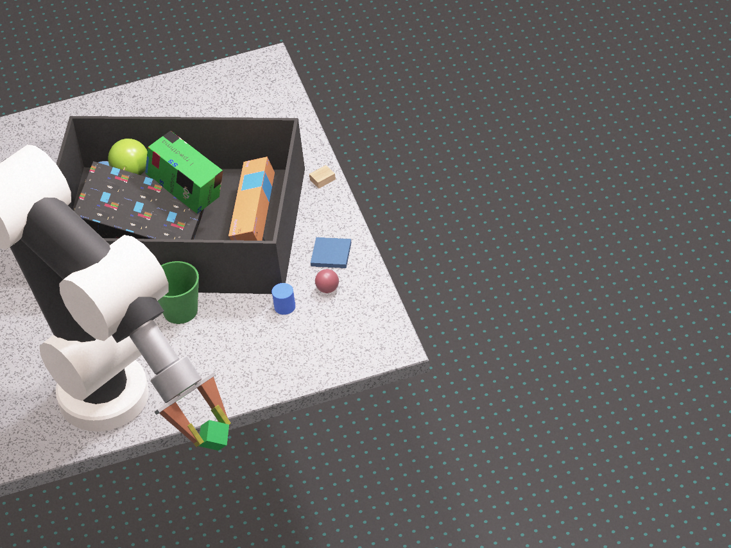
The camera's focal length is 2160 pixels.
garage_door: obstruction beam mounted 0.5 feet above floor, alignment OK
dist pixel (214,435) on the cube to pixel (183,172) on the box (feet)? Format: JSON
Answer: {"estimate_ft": 1.9}
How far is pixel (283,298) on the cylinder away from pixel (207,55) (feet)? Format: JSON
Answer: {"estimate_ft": 5.7}
